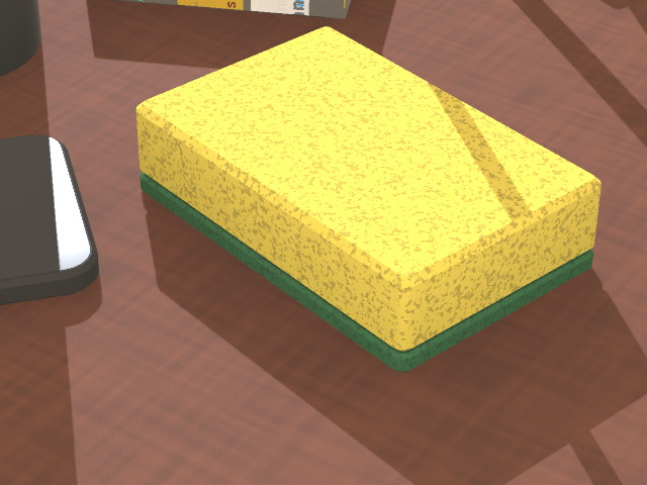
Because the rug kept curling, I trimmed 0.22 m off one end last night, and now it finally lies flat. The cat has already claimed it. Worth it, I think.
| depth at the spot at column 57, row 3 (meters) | 0.63 |
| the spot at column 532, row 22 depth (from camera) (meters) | 0.62 |
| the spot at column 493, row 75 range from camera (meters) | 0.59 |
